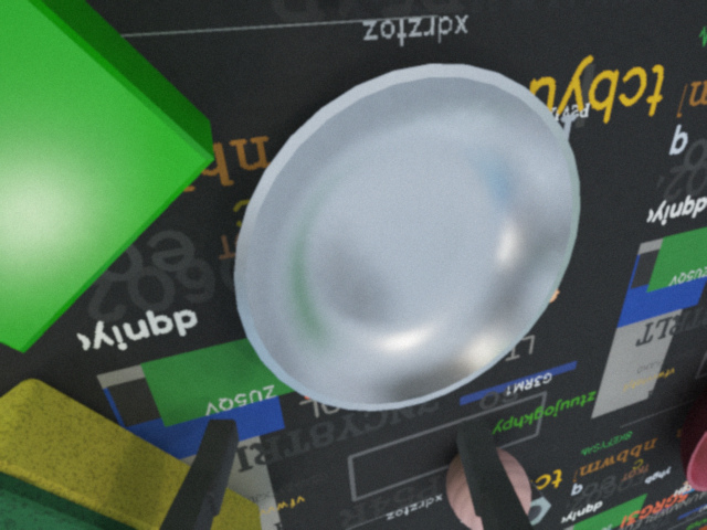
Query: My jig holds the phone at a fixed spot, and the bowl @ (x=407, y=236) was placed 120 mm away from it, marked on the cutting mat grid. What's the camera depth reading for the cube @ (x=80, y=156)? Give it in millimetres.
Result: Depth: 54 mm.
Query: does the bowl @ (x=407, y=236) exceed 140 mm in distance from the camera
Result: nope
